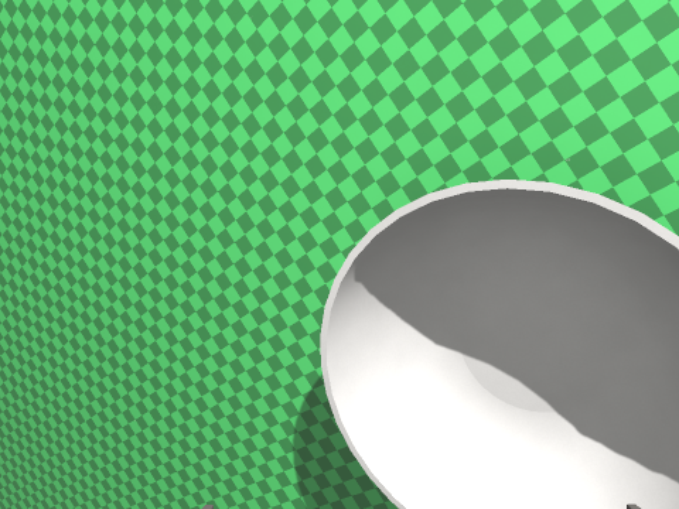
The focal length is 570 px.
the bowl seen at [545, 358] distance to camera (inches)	9.5
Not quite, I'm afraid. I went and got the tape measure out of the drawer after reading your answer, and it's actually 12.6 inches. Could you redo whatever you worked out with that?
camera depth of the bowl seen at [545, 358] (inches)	12.6
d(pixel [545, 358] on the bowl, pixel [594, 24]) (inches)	6.9
